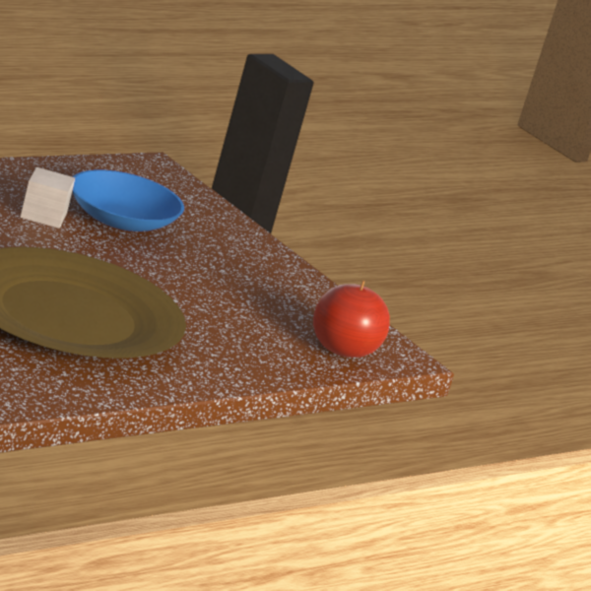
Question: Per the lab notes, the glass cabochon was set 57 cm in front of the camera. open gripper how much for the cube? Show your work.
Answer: Depth ≈ 253.5 cm
Endpoints: (27, 192), (68, 203)
Size in pixels = √((68 − 27)² + (203 − 192)²) = 42 px
Focal length ≈ 2350 px
Physical size = depth × size in pixels ÷ focal length = 253.5 × 42 ÷ 2350 = 4.5 cm
